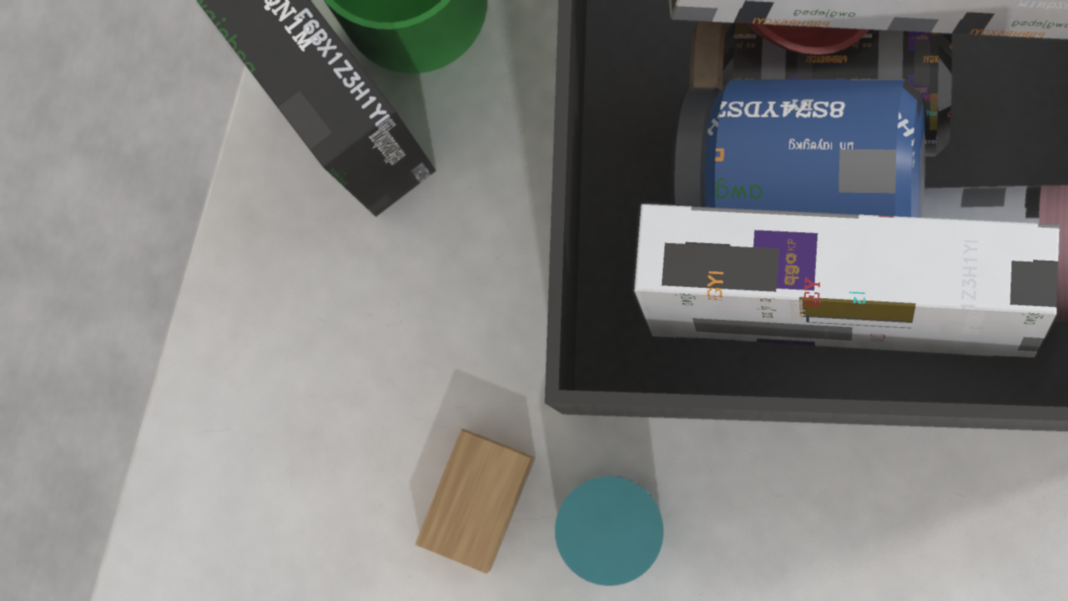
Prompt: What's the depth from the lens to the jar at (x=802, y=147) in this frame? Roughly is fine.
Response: 0.86 m

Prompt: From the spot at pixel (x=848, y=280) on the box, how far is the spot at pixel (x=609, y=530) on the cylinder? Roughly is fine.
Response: 0.23 m

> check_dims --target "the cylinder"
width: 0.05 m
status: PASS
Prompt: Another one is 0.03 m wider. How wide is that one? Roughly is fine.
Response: 0.08 m

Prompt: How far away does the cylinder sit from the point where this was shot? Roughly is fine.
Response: 0.96 m

